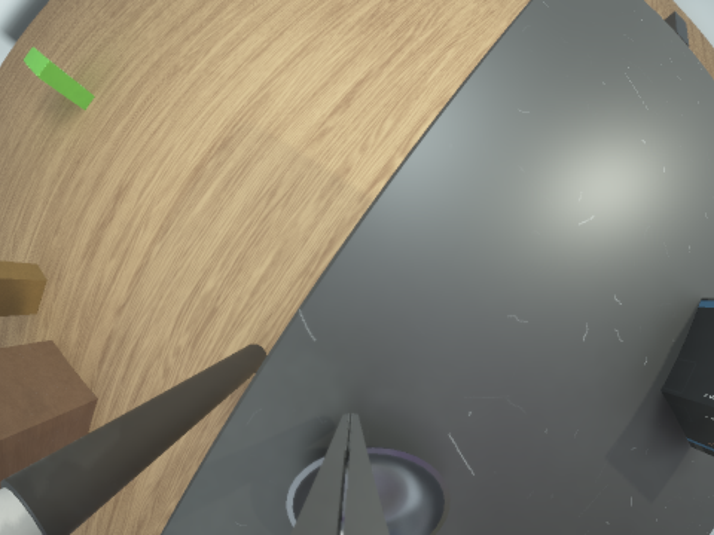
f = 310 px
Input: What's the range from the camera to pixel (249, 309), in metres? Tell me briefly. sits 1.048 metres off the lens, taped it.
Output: The depth of pixel (249, 309) is 1.048 metres.
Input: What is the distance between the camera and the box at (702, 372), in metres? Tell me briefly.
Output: Measured from the camera, the box at (702, 372) is 0.111 metres away.
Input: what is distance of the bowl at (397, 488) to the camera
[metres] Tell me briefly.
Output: The distance between the lens and the bowl at (397, 488) is 0.135 metres.
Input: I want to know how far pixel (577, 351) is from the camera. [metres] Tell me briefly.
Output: The camera sees pixel (577, 351) at a depth of 0.143 metres.
